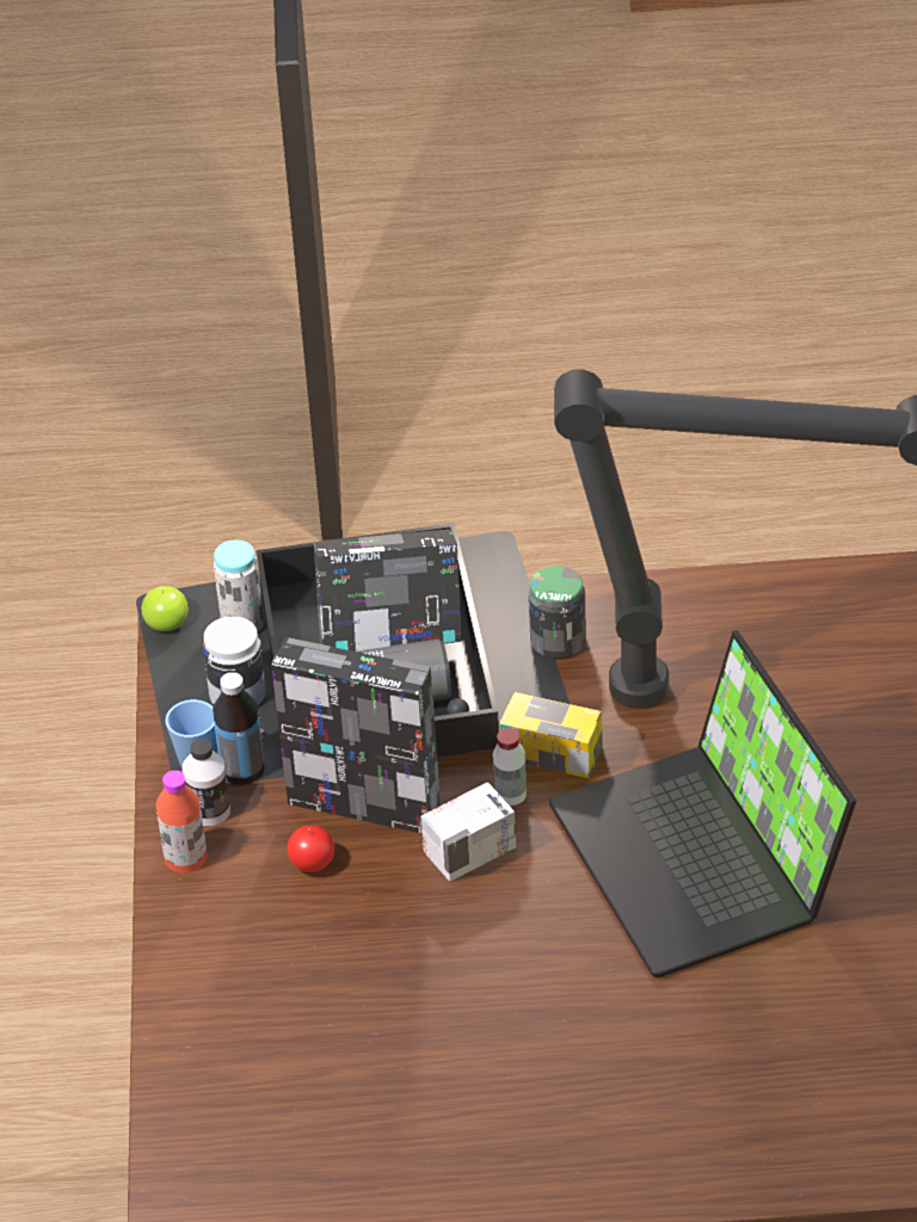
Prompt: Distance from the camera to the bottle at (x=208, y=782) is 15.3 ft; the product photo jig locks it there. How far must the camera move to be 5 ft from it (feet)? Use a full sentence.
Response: That comes to 10.3 ft.

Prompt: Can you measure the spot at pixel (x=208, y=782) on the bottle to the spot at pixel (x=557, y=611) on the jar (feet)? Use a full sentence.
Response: The vector from the spot at pixel (x=208, y=782) on the bottle to the spot at pixel (x=557, y=611) on the jar has a length of 1.9 ft.

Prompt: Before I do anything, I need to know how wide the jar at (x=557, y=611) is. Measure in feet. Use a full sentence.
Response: The width of the jar at (x=557, y=611) is 0.3 ft.

